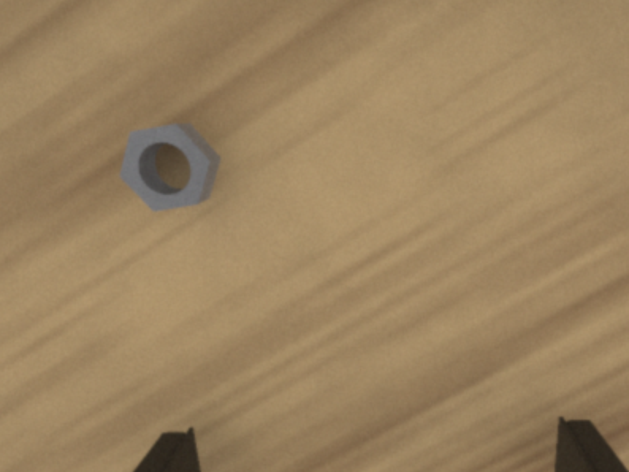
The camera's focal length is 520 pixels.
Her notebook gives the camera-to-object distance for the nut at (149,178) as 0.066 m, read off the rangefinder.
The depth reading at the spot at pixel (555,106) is 0.062 m.
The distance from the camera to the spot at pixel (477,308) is 0.068 m.
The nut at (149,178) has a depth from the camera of 0.066 m.
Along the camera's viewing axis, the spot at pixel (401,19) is 0.062 m out.
